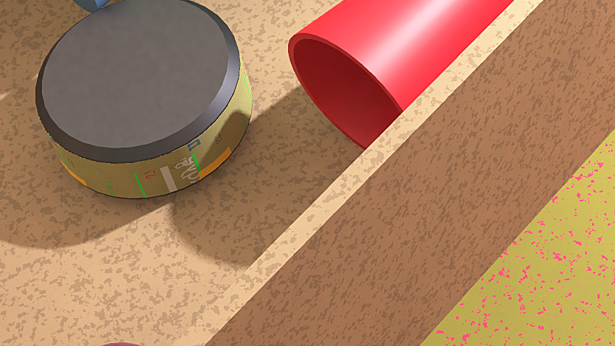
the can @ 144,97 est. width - 8.3 centimetres
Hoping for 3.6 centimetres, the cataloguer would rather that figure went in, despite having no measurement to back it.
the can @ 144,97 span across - 8.3 centimetres
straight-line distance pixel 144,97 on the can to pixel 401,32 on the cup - 11.1 centimetres
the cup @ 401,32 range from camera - 61.1 centimetres
